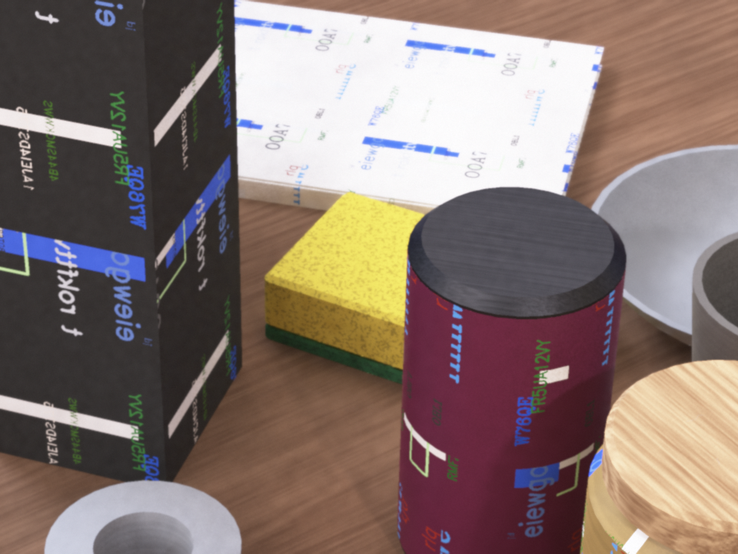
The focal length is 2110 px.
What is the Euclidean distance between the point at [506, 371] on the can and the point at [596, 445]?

roughly 5.3cm

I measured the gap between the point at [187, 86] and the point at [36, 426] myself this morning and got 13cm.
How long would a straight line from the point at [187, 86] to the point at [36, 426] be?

13cm

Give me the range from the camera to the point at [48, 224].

roughly 62.5cm

